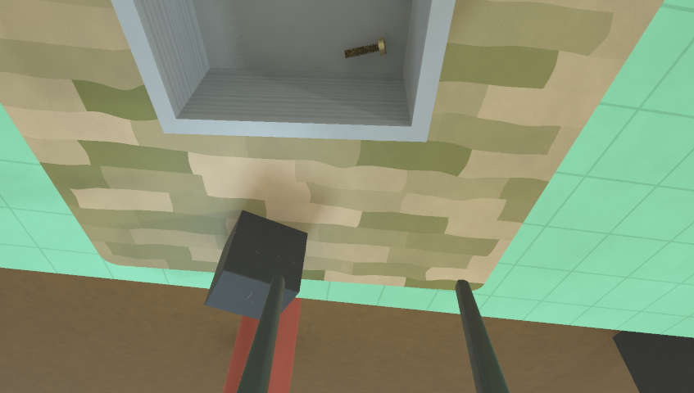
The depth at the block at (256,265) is 229 mm.
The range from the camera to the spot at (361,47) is 164 mm.
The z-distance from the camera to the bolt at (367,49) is 163 mm.
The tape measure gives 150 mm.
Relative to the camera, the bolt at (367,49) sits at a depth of 150 mm.
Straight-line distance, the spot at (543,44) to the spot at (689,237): 184 mm.
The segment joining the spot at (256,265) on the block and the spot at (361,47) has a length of 130 mm.
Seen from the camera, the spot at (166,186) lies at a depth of 219 mm.
